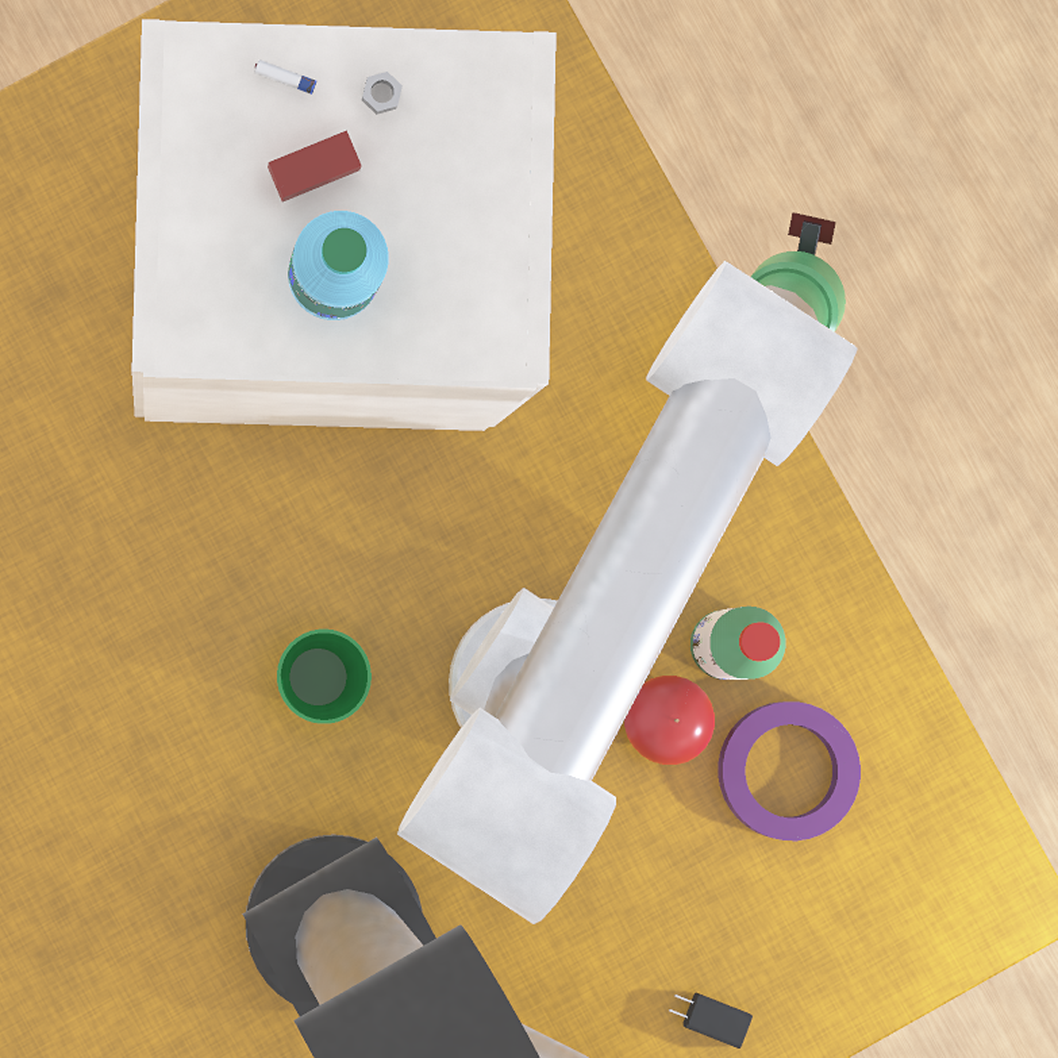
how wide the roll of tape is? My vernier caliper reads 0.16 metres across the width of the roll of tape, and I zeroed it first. 0.16 metres wide.
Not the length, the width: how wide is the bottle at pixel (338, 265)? 0.09 metres wide.
